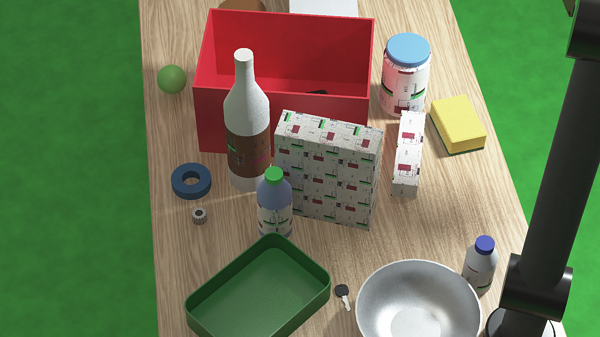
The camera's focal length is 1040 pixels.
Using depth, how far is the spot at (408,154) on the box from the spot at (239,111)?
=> approximately 1.1 feet
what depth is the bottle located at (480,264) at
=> approximately 5.4 feet
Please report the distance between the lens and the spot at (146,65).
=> approximately 6.6 feet
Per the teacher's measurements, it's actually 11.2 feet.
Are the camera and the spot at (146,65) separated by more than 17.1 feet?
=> no
